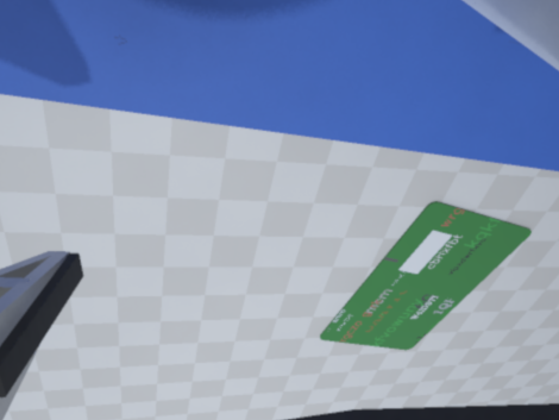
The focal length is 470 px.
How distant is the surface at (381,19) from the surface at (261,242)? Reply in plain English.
Going straight from the surface at (261,242) to the surface at (381,19) covers 8.2 centimetres.

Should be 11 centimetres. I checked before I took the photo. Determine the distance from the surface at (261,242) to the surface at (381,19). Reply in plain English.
In the real scene, the surface at (261,242) and the surface at (381,19) are separated by 11 centimetres, point to point.

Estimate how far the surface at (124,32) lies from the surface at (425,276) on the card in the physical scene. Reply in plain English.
Between the surface at (425,276) on the card and the surface at (124,32), the distance is 19.7 centimetres.

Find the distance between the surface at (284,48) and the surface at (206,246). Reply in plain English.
Going straight from the surface at (284,48) to the surface at (206,246) covers 9.9 centimetres.

